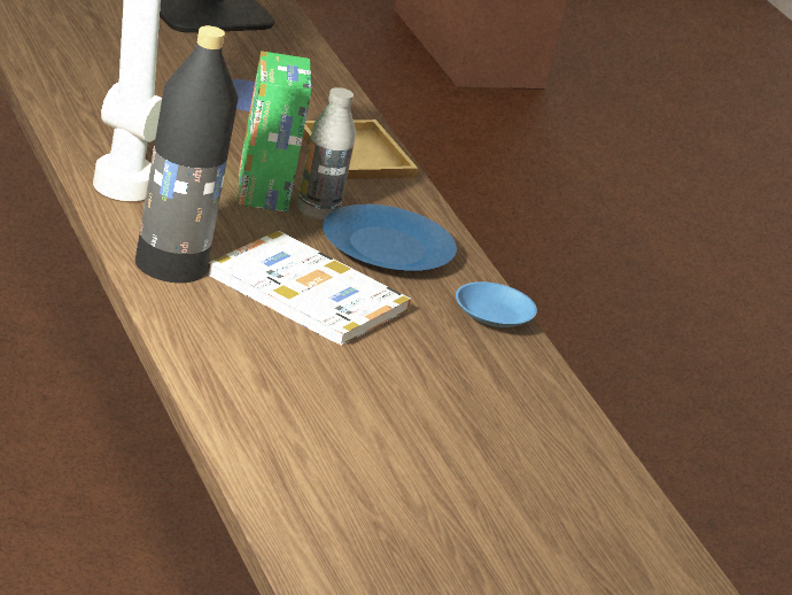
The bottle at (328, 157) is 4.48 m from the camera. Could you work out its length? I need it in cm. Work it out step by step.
Depth ≈ 448.0 cm (as stated)
Edges: (316, 217), (342, 89)
Size in pixels = √((342 - 316)² + (217 - 89)²) = 131 px
Focal length ≈ 2770 px
Real size = depth · size in pixels / focal length = 448.0 · 131 / 2770 = 21.2 cm
